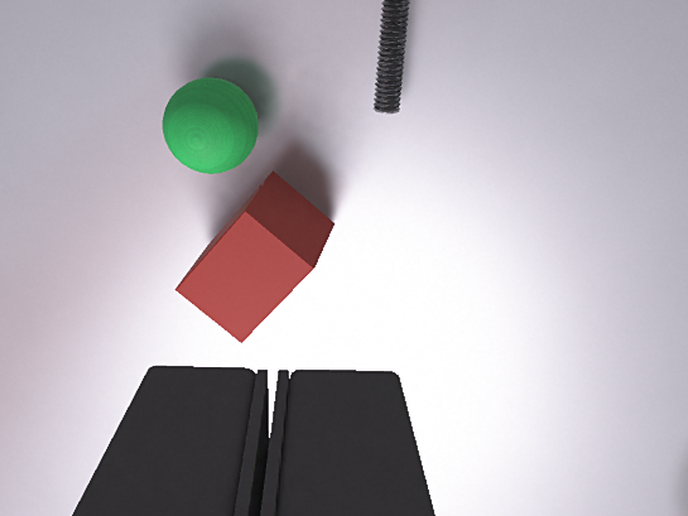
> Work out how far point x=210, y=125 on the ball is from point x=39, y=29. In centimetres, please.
8.7
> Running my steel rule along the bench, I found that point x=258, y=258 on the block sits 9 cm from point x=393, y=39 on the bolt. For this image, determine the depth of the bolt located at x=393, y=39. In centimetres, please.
31.4
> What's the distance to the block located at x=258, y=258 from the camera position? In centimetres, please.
32.4
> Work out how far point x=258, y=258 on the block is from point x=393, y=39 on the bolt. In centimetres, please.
9
